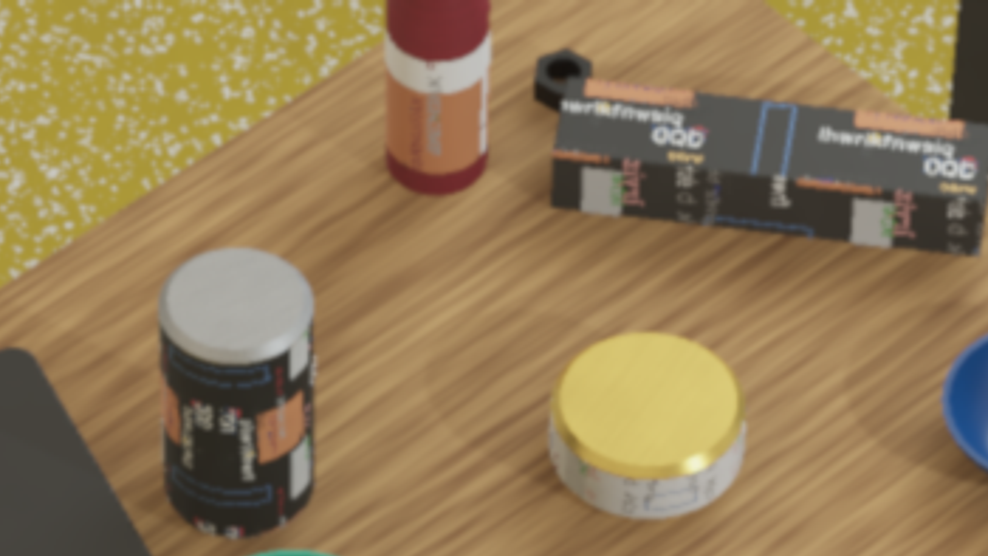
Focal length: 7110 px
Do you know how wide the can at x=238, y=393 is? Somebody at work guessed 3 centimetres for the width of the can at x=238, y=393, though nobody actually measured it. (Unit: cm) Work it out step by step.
Depth ≈ 302.4 cm
Opposite edges: (163, 395), (312, 392)
Size in the image = √((312 - 163)² + (395 - 392)²) = 149 px
True size = depth × size in the image / focal length = 302.4 × 149 / 7110 = 6.3 cm
